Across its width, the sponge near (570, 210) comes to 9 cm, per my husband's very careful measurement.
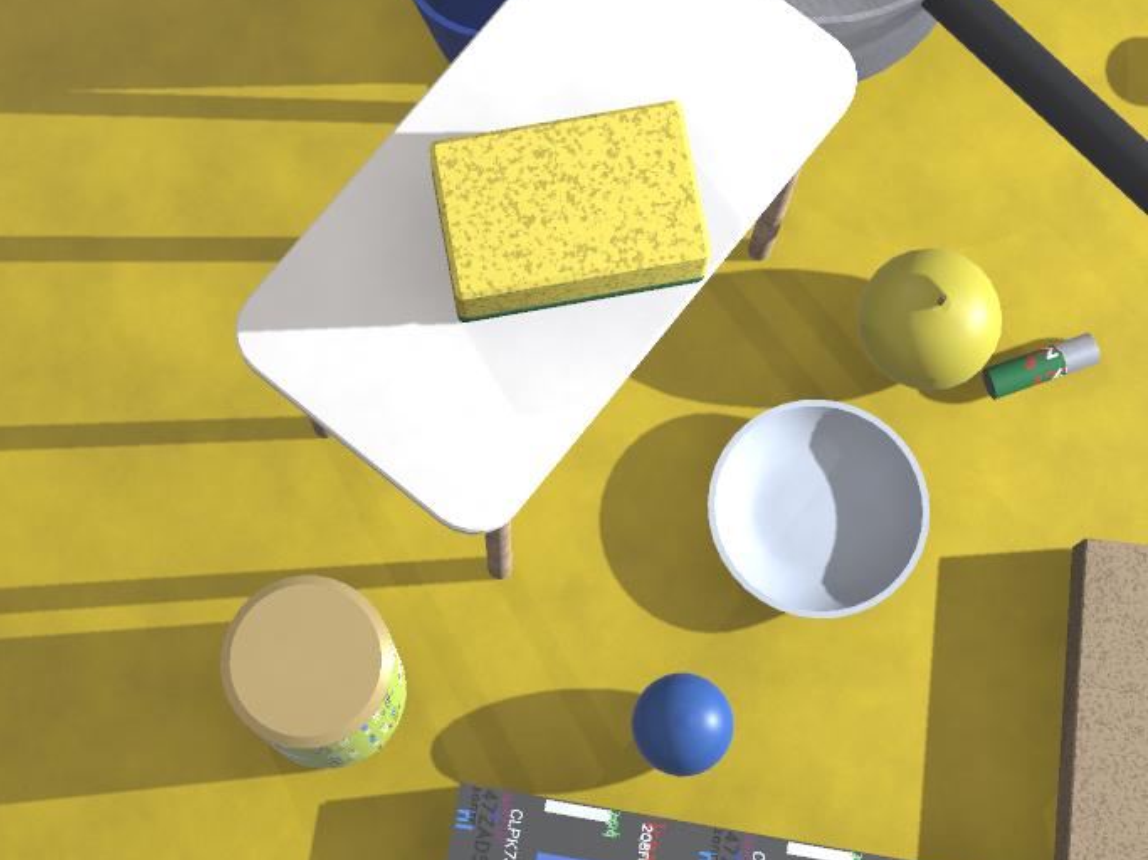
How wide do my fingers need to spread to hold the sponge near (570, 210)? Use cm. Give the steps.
Actual size ≈ 9.0 cm (given)
There's nothing to calculate: the width is 9.0 cm.
